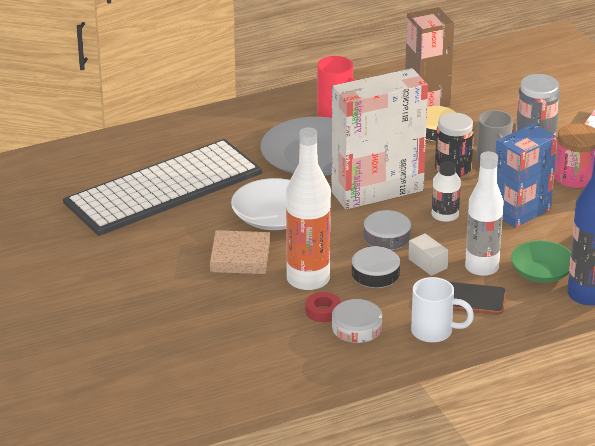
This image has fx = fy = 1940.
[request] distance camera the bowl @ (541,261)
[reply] Approximately 3.44 m
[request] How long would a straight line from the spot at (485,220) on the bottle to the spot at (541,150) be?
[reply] Approximately 0.21 m
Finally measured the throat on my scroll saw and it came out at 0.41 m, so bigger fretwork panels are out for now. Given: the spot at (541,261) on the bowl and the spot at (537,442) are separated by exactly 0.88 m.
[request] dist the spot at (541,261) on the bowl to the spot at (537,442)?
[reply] 0.88 m
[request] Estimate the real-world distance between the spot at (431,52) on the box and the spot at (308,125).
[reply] Approximately 0.28 m
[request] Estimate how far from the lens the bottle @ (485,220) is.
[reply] Approximately 3.36 m
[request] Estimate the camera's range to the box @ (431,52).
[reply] Approximately 3.81 m
